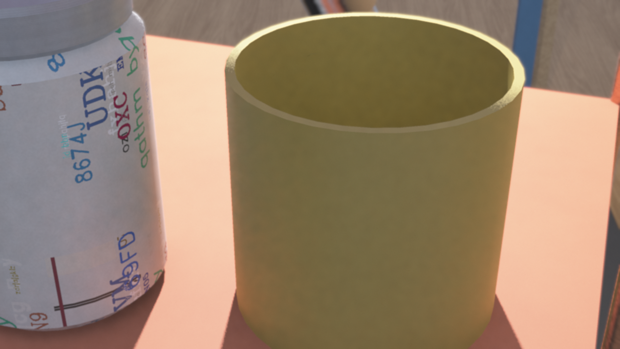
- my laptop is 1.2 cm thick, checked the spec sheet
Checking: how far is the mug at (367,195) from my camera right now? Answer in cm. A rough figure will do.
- 24 cm.
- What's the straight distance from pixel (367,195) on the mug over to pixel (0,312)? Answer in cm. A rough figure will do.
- 13 cm.
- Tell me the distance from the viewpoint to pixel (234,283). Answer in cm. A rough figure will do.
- 31 cm.
